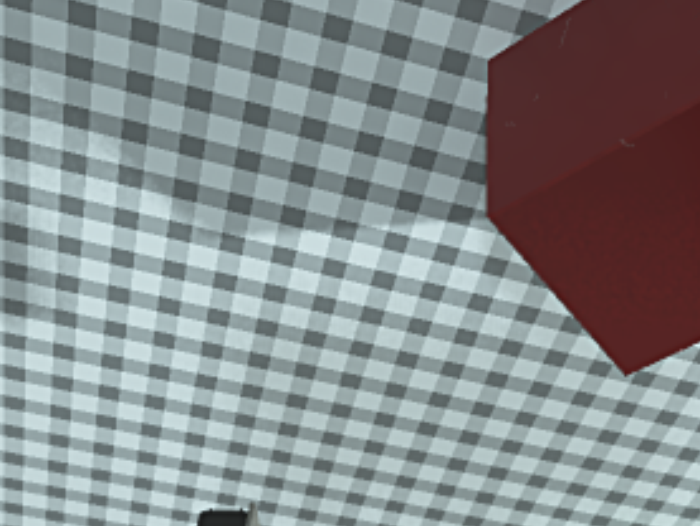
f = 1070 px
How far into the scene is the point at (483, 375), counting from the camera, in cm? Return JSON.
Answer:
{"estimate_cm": 20.3}
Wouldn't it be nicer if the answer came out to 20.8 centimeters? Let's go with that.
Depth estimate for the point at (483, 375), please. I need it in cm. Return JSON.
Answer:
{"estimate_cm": 20.3}
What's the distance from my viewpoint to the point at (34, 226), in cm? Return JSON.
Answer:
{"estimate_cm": 19}
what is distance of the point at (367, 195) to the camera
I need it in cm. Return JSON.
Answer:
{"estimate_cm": 17.9}
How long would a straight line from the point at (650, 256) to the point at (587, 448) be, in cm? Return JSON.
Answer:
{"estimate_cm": 9.1}
